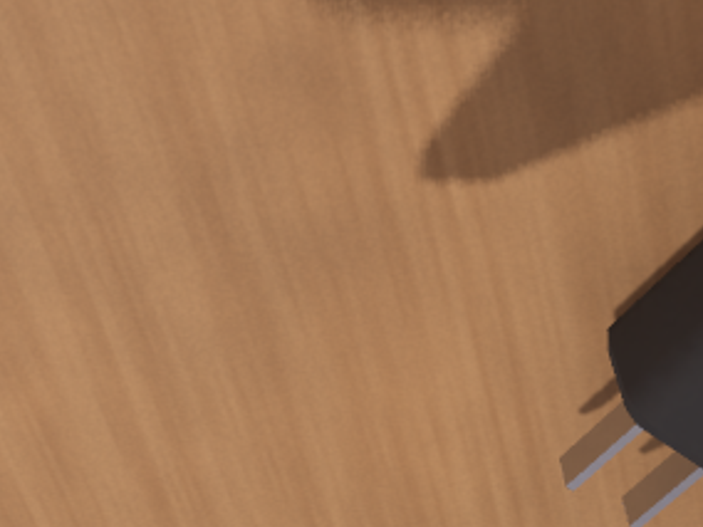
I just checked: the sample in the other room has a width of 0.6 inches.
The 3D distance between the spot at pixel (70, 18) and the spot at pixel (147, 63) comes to 0.4 inches.
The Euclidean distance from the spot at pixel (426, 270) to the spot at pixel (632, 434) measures 1.4 inches.
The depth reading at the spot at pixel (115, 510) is 8.9 inches.
